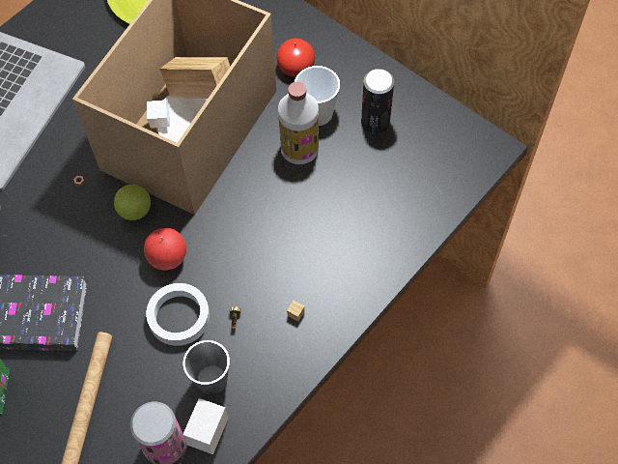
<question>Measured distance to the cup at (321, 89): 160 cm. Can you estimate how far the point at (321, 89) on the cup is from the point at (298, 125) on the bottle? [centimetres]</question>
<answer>15 cm</answer>
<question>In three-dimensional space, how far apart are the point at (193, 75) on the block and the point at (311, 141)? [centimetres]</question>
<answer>21 cm</answer>
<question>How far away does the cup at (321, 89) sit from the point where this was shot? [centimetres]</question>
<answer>160 cm</answer>
